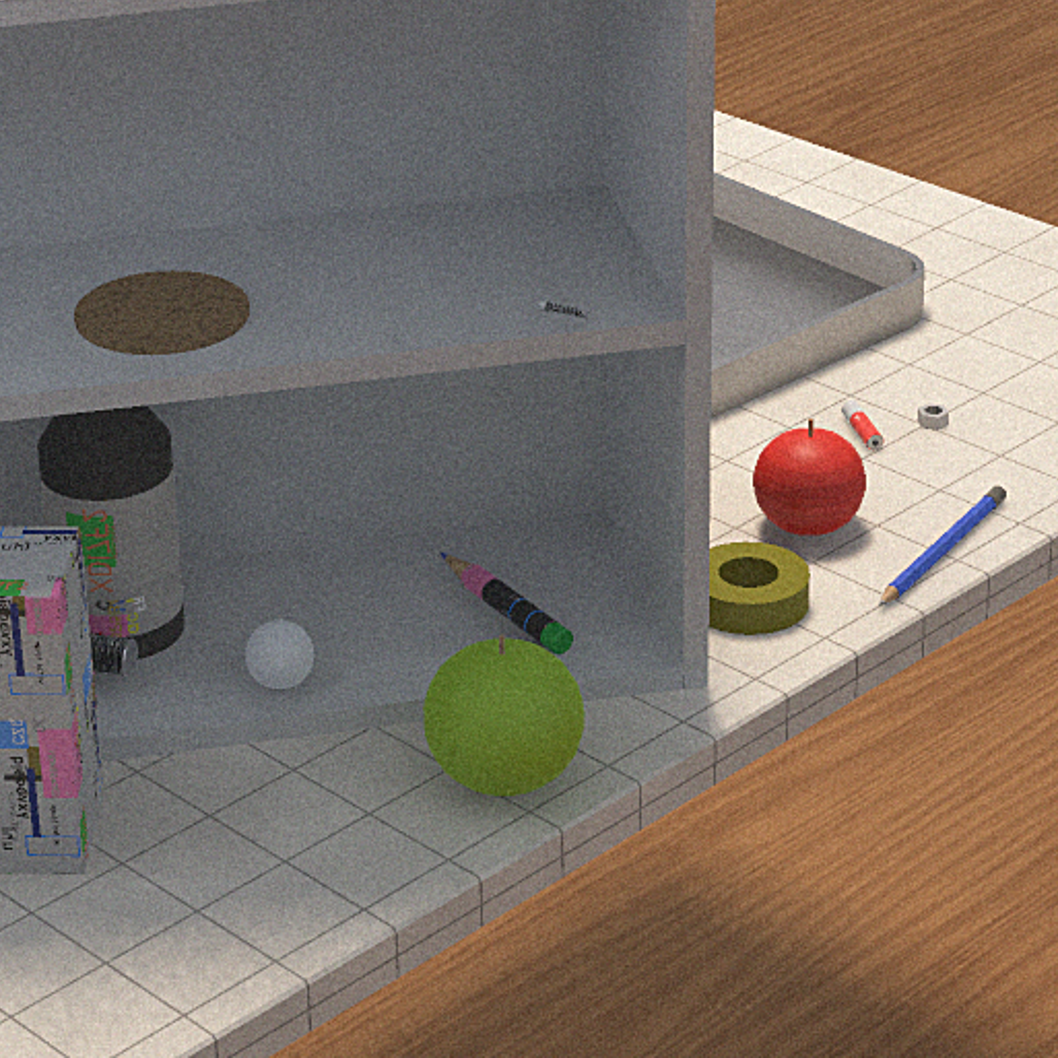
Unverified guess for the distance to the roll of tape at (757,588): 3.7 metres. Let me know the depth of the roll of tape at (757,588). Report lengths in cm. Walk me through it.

Physical size ≈ 5.2 cm
Edge pixels: (710, 588), (809, 588)
Size in pixels = 809 - 710 = 99 px
Focal length ≈ 3370 px
Distance from the camera = focal length * physical size / size in pixels = 3370 * 5.2 / 99 = 177.0 cm
